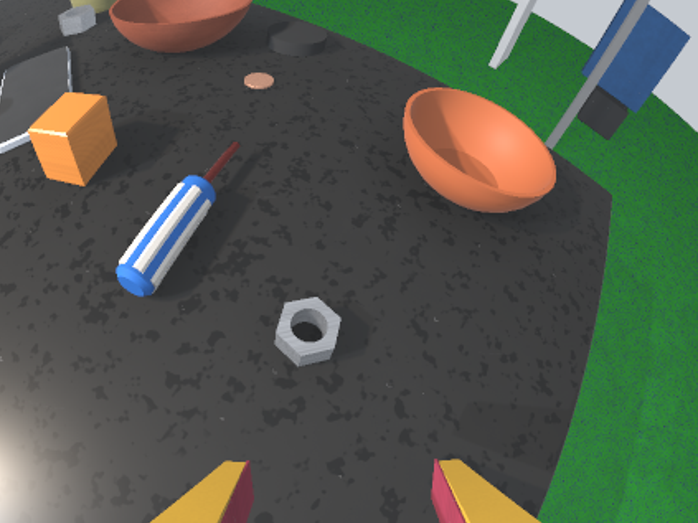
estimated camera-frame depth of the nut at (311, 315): 17.9 centimetres
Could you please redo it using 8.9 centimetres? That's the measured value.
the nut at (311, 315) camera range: 8.9 centimetres
